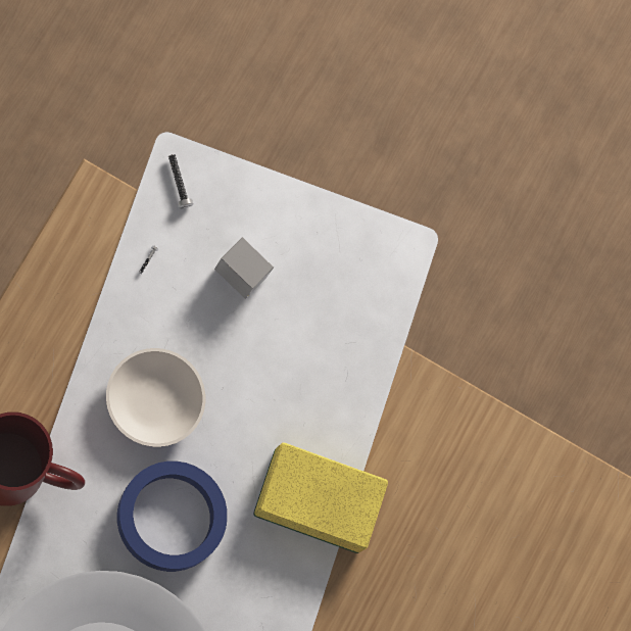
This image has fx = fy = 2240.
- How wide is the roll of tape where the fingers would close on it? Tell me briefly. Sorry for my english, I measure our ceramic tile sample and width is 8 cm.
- I'd estimate 10 cm.
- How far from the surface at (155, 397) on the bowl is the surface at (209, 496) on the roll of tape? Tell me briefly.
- Around 11 cm.
